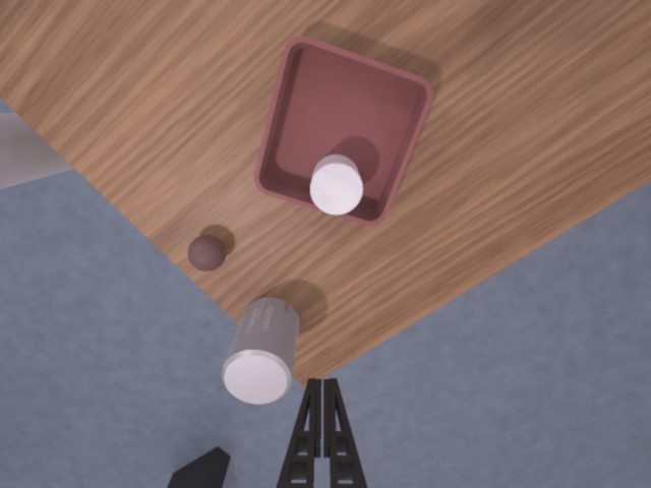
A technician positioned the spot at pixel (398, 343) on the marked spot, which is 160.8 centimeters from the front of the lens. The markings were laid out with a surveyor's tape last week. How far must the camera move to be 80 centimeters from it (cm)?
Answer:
80.8 centimeters
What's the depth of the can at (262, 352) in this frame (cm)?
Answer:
42.9 centimeters
